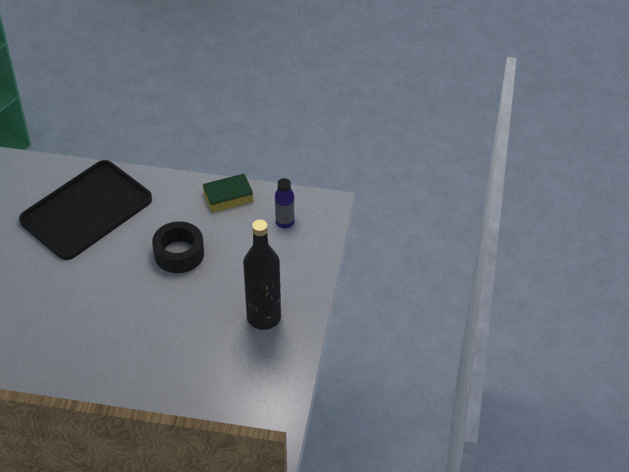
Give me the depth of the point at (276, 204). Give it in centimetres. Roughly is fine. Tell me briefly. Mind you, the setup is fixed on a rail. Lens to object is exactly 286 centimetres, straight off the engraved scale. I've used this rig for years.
The depth of the point at (276, 204) is 286 centimetres.

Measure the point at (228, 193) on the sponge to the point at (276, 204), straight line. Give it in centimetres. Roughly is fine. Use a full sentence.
Measured point to point, the point at (228, 193) on the sponge and the point at (276, 204) are 14 centimetres apart.

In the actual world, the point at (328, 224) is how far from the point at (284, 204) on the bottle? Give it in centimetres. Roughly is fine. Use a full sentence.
A string stretched from the point at (284, 204) on the bottle to the point at (328, 224) would measure 13 centimetres.

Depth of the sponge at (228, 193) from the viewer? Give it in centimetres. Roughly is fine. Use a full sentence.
Relative to the camera, the sponge at (228, 193) sits at a depth of 293 centimetres.

